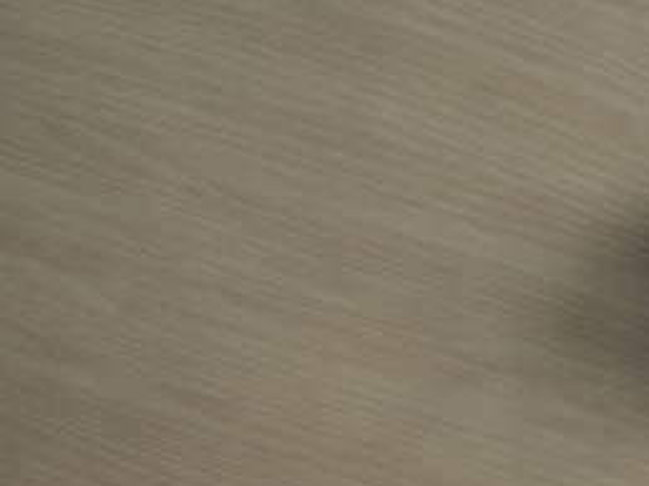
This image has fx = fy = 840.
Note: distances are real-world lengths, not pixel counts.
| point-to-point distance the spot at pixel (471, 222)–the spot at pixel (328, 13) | 9.1 centimeters |
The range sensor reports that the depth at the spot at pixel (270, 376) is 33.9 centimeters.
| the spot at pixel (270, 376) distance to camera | 33.9 centimeters |
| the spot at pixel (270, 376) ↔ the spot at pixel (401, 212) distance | 8.8 centimeters |
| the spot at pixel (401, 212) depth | 31 centimeters |
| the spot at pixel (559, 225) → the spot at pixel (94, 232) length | 18 centimeters |
